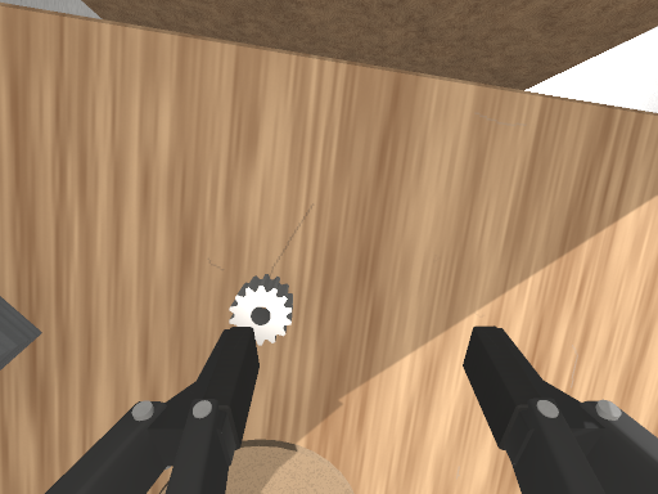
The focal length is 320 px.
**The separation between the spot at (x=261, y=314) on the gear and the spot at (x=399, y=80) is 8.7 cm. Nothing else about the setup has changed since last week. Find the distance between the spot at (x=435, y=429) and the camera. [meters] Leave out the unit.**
0.123

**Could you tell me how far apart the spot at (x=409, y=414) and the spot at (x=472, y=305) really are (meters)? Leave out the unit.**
0.047

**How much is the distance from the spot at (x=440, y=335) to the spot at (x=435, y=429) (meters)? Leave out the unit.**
0.038

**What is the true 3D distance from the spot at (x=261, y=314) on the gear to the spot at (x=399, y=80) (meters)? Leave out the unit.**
0.087

